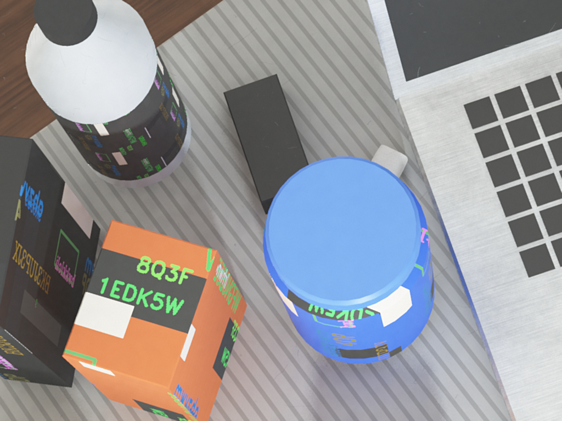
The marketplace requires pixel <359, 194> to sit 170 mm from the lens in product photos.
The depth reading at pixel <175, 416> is 1009 mm.
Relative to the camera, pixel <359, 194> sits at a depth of 911 mm.
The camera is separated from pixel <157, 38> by 1913 mm.
